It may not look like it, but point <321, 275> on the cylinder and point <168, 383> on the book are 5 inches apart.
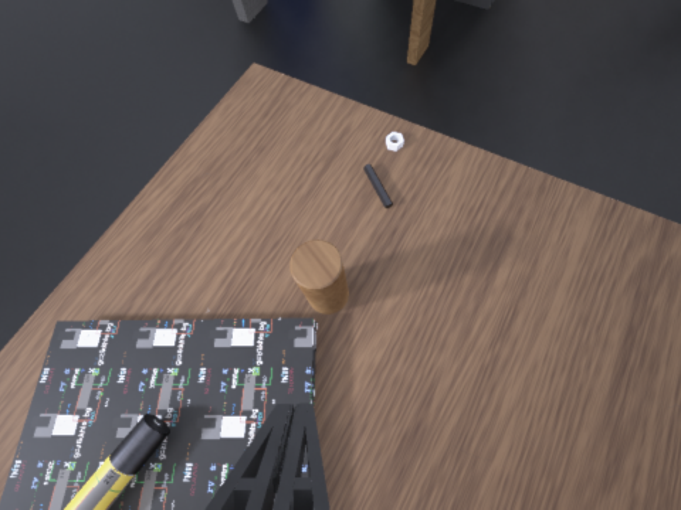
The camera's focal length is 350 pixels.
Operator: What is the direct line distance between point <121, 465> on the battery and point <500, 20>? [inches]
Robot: It comes to 84 inches.
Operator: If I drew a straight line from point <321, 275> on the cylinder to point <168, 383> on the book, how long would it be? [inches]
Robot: Straight line: 5 inches.
